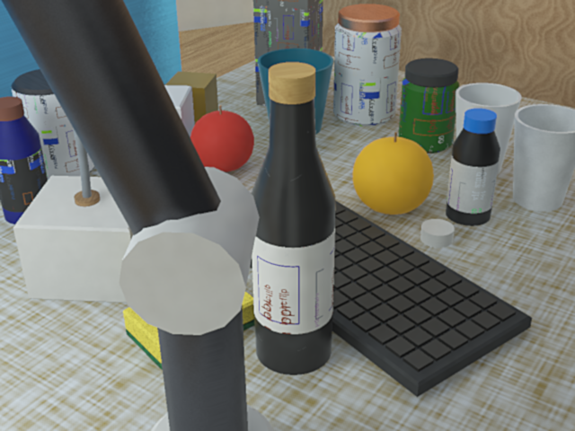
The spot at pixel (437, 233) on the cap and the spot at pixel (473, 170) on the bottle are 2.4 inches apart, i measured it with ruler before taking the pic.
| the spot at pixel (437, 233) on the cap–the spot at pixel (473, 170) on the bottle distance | 2.4 inches |
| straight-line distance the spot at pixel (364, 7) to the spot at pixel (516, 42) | 10.1 inches |
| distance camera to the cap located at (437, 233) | 25.1 inches |
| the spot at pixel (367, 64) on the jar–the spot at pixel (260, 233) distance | 15.6 inches |
